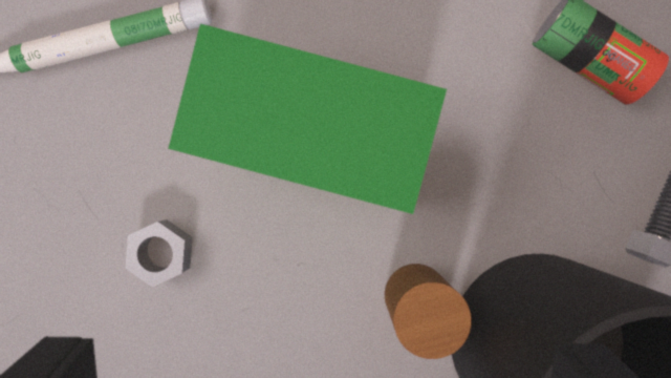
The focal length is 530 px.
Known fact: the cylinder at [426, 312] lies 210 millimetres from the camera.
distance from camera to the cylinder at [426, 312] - 210 millimetres.
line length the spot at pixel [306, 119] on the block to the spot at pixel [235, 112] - 25 millimetres.
